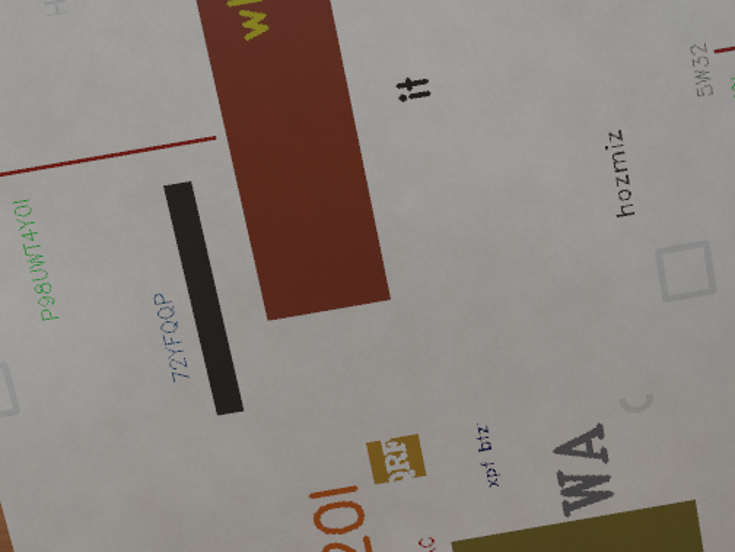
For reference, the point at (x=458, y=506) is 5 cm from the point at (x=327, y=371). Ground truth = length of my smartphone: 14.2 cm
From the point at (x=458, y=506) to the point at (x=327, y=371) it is 5 cm.
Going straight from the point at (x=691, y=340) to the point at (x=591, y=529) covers 5.8 cm.
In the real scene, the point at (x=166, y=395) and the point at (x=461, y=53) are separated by 11.4 cm, point to point.
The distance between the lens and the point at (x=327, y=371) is 65.7 cm.
